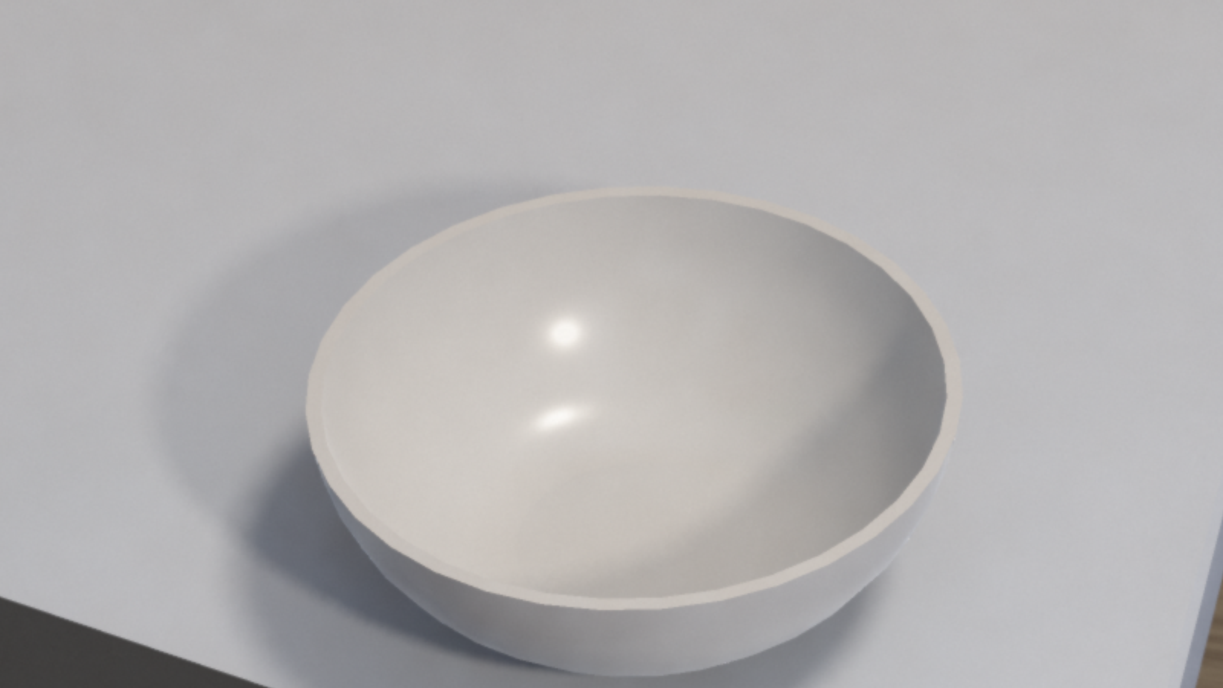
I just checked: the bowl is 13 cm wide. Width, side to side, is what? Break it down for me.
Real span ≈ 13.0 cm (your figure)
No estimate is needed, so the answer is 13.0 cm.
